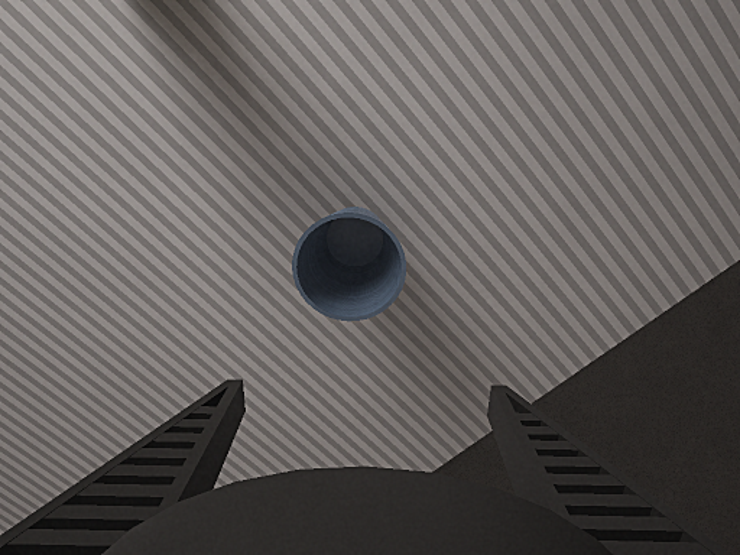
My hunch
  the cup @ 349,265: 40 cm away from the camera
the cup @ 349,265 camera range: 35.6 cm
